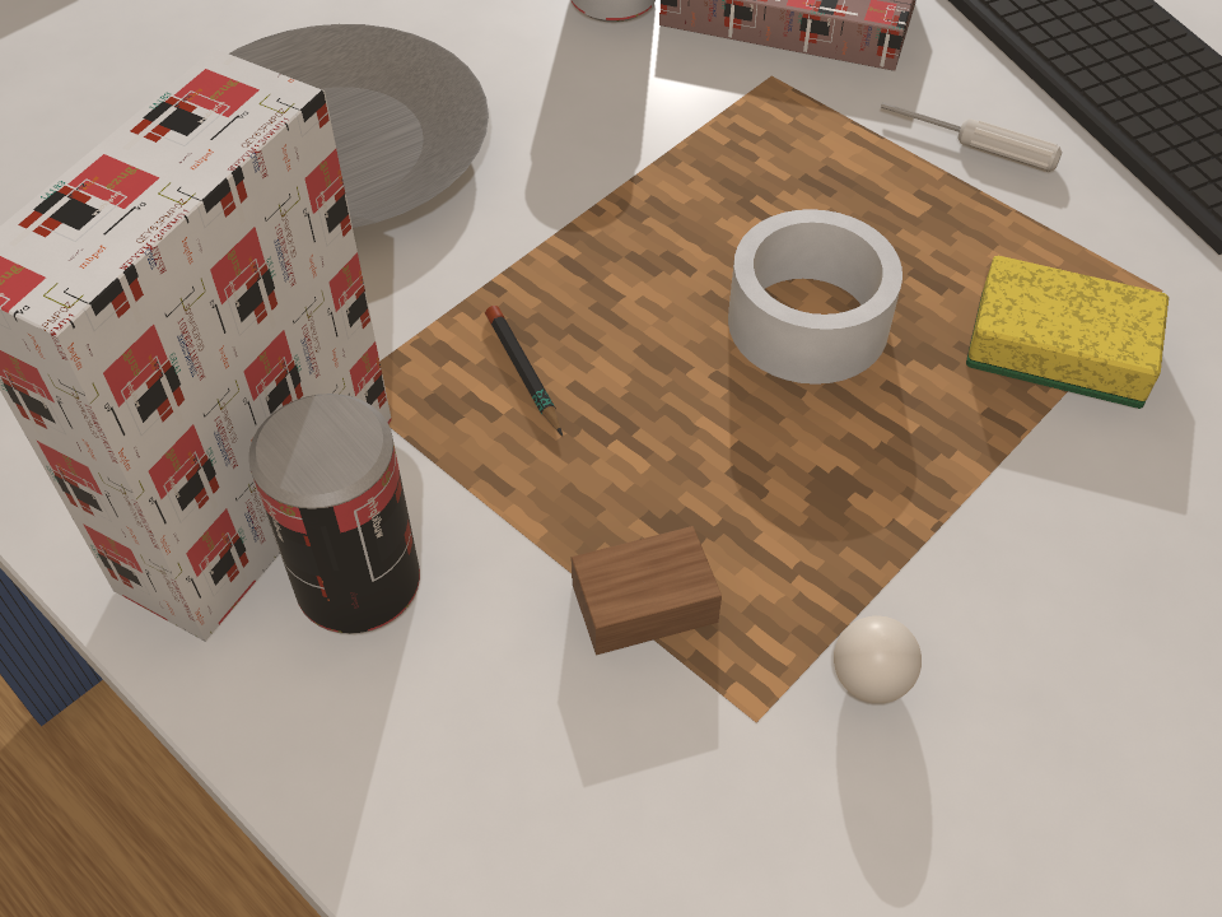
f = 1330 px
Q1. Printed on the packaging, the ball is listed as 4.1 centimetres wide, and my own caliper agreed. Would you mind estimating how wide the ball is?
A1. 4.1 centimetres

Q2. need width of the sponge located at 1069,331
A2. Approx. 7.2 centimetres

